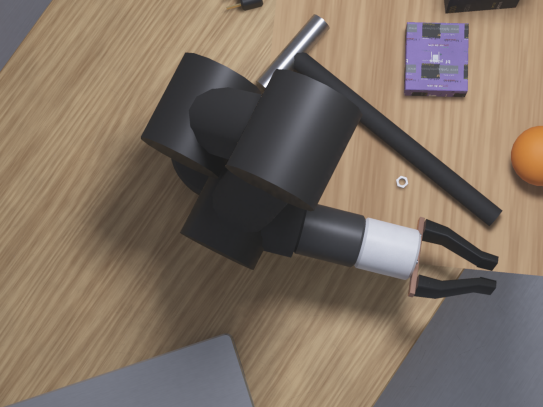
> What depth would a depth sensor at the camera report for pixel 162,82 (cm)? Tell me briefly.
Estimated at 126.1 cm.
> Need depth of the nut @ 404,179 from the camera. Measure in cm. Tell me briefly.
The camera is 121.8 cm from the nut @ 404,179.
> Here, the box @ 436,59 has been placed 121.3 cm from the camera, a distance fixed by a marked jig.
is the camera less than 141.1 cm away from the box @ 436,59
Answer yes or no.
yes
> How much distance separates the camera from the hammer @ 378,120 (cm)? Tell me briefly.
The depth is 121.1 cm.
